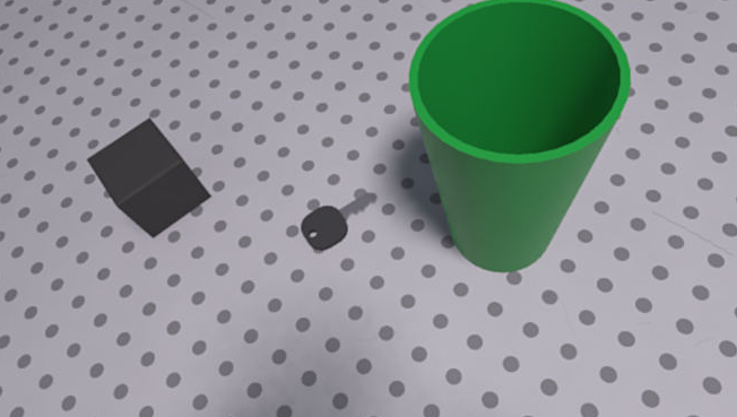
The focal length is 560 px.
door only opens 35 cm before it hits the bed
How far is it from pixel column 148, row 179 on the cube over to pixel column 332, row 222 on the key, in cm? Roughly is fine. about 9 cm
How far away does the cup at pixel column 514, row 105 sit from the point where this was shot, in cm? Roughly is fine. about 23 cm
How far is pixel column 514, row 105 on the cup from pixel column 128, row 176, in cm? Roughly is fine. about 18 cm
